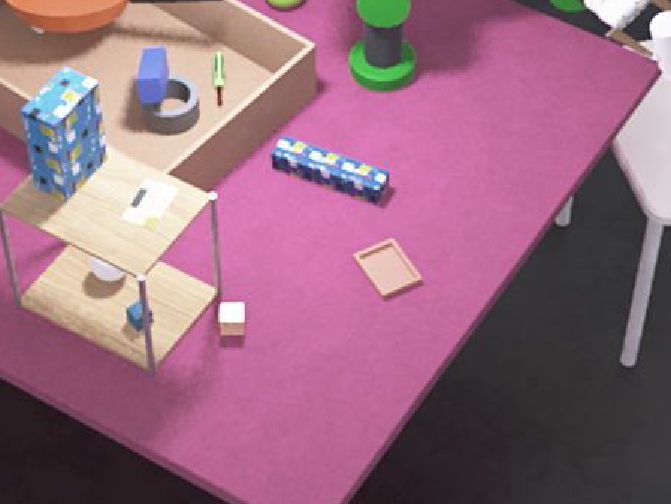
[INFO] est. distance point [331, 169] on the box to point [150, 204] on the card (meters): 0.42
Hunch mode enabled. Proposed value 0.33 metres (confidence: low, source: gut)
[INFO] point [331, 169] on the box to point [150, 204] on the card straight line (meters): 0.42
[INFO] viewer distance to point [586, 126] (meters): 3.27
